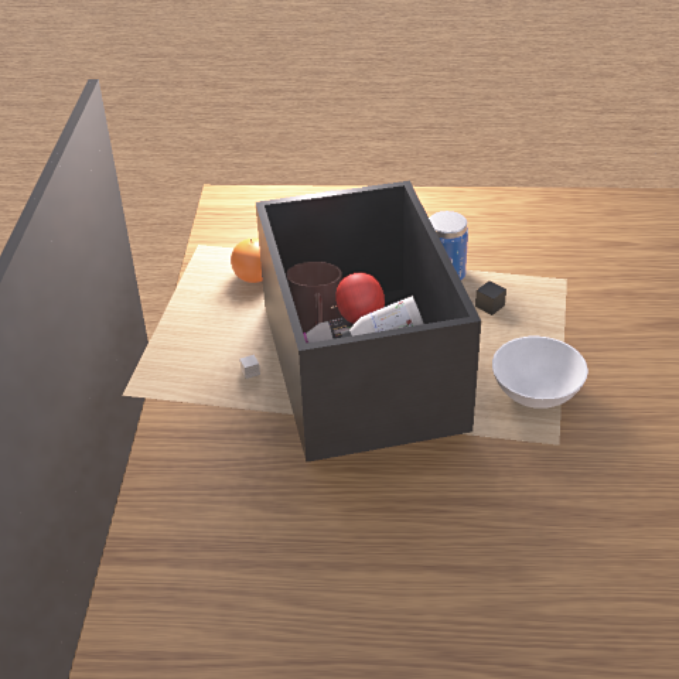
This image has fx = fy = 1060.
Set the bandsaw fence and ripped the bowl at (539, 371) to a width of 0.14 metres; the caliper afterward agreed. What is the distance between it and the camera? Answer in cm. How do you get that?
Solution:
True size = 14.0 cm (given)
Opposite edges: (494, 372), (586, 372)
Size in pixels = 586 - 494 = 92 px
Depth = focal length * true size / size in pixels = 1060 * 14.0 / 92 = 161.3 cm
